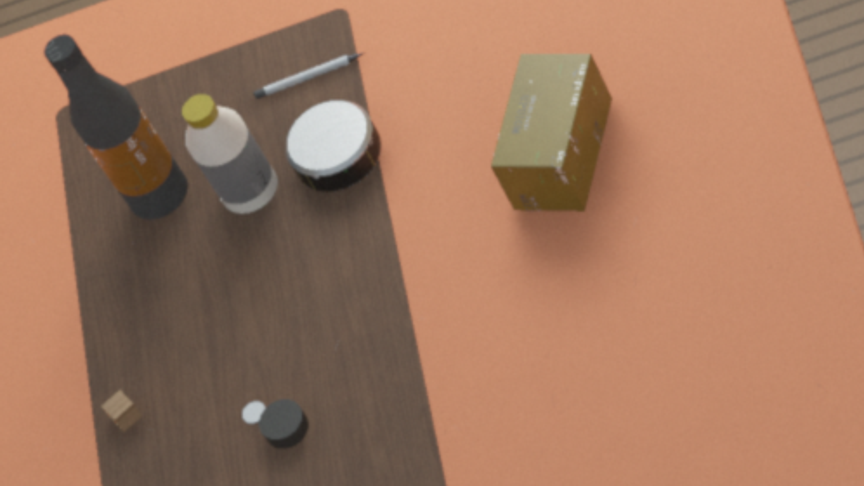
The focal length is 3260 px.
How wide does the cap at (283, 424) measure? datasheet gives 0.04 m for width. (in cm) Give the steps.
Physical size = 4.0 cm, as given
Answer: 4.0 cm
